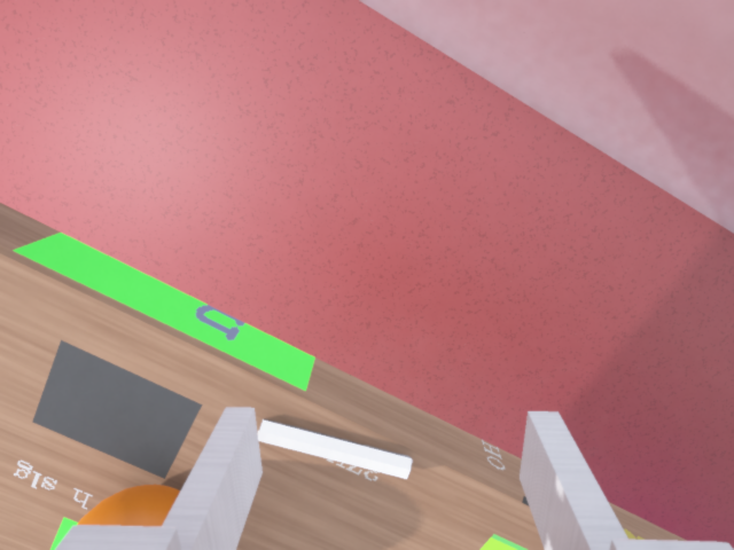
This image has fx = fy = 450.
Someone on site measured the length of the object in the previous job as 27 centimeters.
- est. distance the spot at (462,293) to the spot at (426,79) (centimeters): 43.8
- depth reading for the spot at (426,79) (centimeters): 83.5
